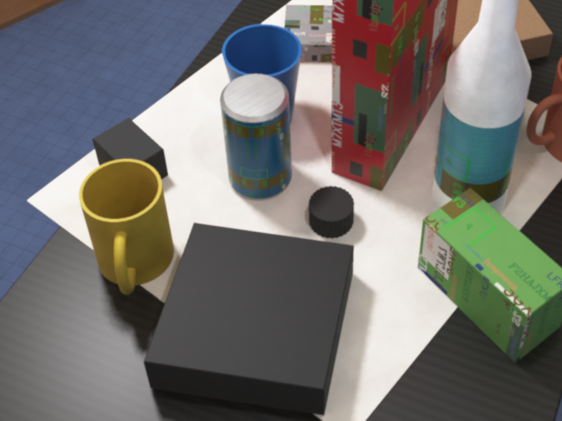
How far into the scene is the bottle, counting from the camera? 84 cm
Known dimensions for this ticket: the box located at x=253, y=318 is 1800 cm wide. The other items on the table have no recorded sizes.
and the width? Roughly 15.7 cm. The 1800 cm figure must have the wrong number or unit.
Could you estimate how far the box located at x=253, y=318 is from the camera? 83.6 cm
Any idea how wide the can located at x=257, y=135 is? 6.4 cm
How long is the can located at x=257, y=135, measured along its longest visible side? 13.1 cm
